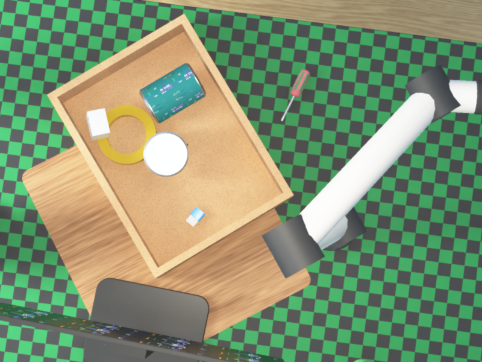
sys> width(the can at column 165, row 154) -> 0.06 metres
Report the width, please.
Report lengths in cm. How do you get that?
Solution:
Actual size ≈ 6.0 cm (from the question)
Answer: 6.0 cm
